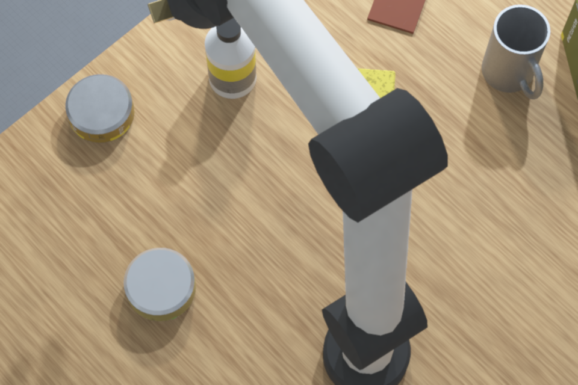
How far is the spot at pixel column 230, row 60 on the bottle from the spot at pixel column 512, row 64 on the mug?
About 352 millimetres
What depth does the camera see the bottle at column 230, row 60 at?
About 1532 millimetres
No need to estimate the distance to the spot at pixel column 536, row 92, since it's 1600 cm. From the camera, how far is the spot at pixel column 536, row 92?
I think there's been a mix-up: it looks like 1556 millimetres, not 1600 cm.
